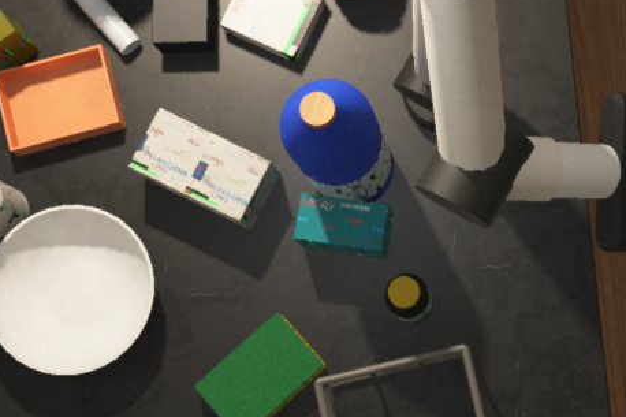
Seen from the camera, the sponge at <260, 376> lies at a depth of 1.63 m.
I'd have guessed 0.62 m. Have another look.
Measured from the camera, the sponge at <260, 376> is 1.63 m away.
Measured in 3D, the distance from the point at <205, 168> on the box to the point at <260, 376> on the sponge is 0.22 m.
